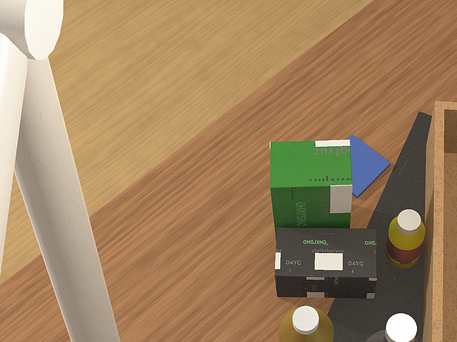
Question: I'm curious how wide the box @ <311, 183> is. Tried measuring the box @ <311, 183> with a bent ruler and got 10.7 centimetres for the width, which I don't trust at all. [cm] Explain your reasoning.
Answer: Depth ≈ 110.7 cm
Edges: (270, 191), (352, 188)
Span in the image = sqrt((352 - 270)^2 + (191 - 188)^2) = 82 px
Focal length ≈ 900 px
True span = depth * span in the image / focal length = 110.7 * 82 / 900 = 10.1 cm
